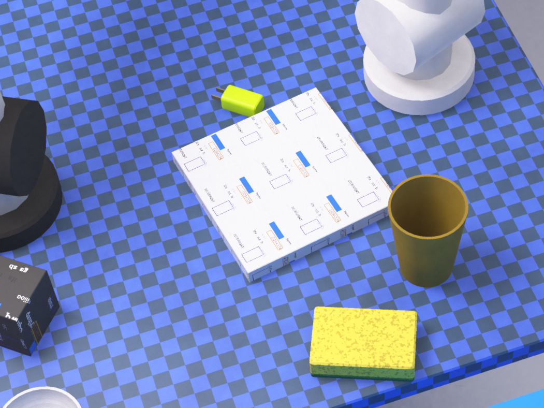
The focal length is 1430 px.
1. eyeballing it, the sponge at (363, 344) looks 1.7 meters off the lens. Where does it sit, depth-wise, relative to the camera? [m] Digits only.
1.51
